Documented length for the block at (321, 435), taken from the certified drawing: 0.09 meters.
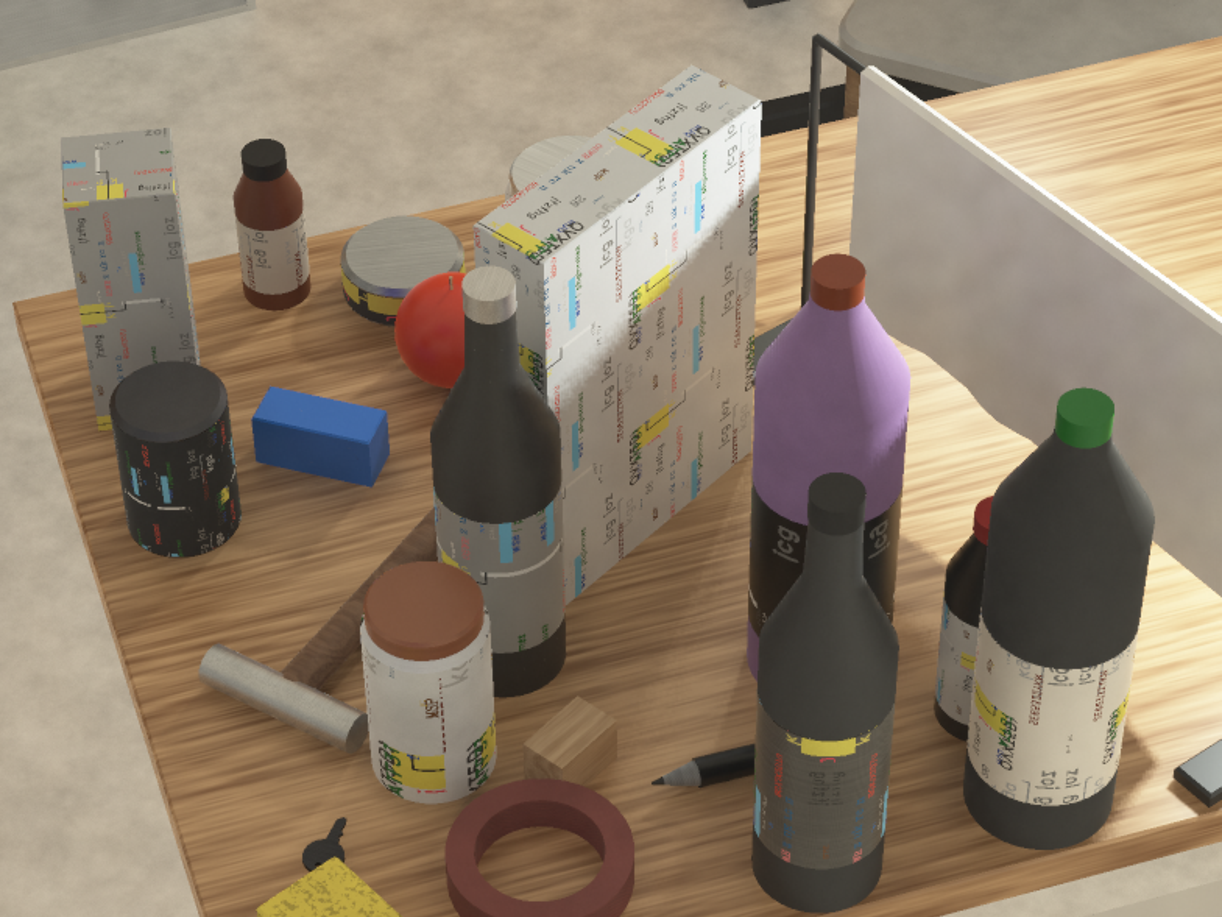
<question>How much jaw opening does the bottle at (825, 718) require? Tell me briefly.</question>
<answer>0.07 meters wide.</answer>
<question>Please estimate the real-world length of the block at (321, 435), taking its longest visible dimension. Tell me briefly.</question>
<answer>0.09 meters end to end.</answer>
